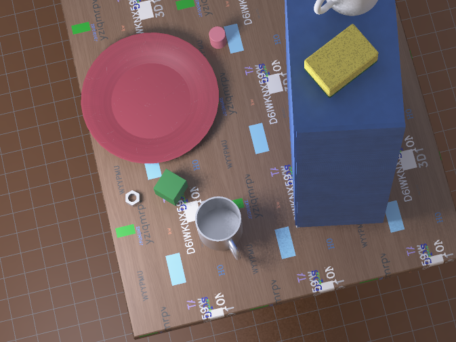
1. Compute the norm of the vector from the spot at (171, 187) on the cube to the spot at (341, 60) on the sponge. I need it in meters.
Close to 0.68 meters.
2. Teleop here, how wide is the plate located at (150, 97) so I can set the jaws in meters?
0.26 meters, roughly.
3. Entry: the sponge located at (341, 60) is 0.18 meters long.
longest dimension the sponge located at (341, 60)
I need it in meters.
0.18 meters.
